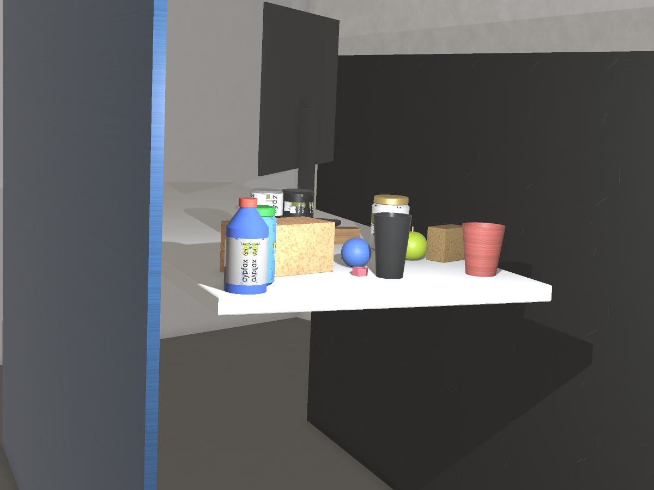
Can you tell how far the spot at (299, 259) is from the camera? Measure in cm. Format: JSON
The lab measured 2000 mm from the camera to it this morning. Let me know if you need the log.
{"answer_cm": 200}
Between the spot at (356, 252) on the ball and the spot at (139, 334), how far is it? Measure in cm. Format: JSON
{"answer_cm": 48}
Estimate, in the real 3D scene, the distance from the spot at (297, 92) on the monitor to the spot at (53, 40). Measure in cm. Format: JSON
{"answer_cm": 56}
